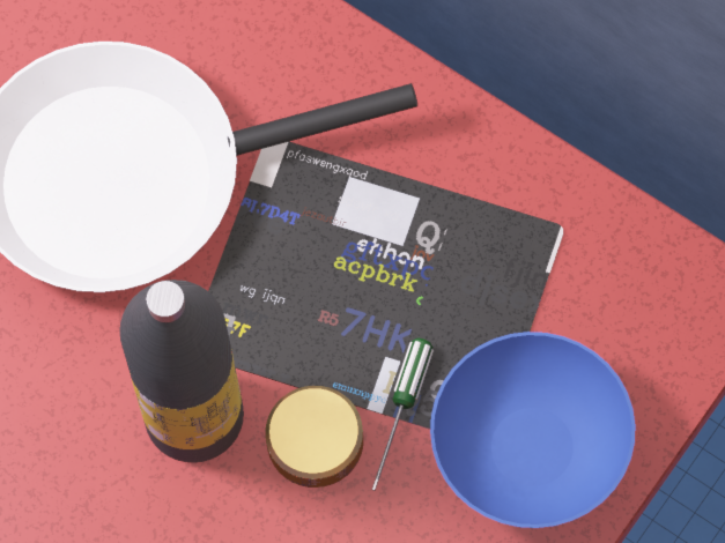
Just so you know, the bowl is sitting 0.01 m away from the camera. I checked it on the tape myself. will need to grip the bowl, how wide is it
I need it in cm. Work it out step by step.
0.01 m can't be right, so I'll go by the picture.
Depth ≈ 321.6 cm
Edge pixels: (430, 429), (634, 429)
Apparent size = 634 - 430 = 204 px
Focal length ≈ 3720 px
Physical size = depth * apparent size / focal length = 321.6 * 204 / 3720 = 17.6 cm
